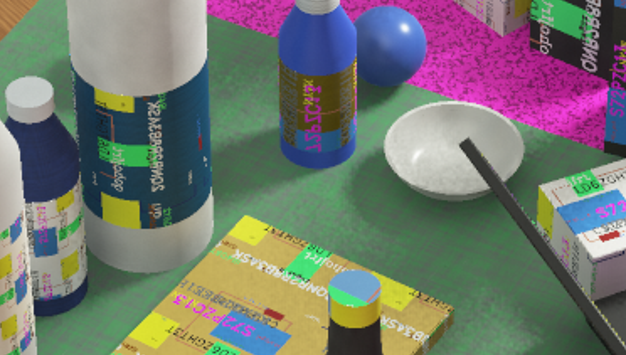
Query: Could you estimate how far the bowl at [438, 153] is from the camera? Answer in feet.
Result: 7.7 feet
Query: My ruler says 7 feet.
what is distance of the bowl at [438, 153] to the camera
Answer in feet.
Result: 7 feet
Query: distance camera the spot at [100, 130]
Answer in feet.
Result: 6.5 feet
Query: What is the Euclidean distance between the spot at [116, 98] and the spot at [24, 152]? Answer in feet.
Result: 0.2 feet
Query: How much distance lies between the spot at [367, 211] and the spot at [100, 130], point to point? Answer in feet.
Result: 0.6 feet
